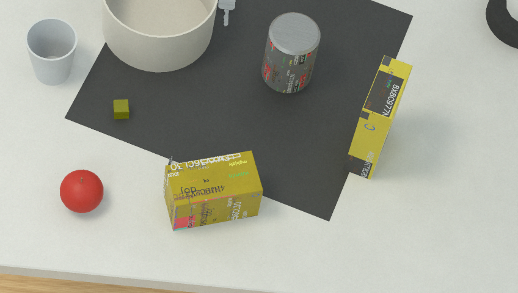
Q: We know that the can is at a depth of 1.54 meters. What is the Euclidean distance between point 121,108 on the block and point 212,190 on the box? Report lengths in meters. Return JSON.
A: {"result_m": 0.16}
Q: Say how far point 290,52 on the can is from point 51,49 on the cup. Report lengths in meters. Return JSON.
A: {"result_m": 0.26}
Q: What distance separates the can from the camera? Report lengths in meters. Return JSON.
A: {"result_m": 1.54}
